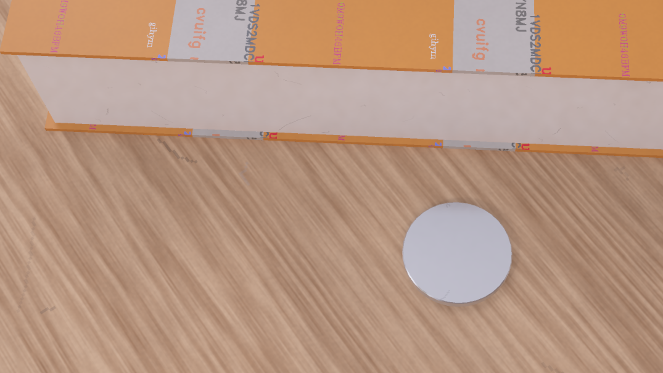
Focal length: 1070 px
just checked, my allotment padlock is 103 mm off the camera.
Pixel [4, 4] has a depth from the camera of 246 mm.
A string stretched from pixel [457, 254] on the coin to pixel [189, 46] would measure 67 mm.
